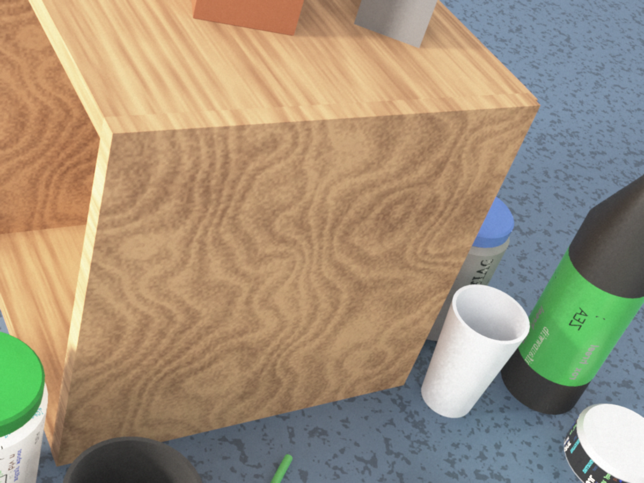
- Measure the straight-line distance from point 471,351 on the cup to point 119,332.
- 11.7 inches
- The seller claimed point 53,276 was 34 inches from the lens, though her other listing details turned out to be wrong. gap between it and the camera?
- 33.1 inches
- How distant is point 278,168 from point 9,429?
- 8.7 inches
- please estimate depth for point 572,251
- 32.4 inches
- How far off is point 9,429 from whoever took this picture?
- 22.7 inches
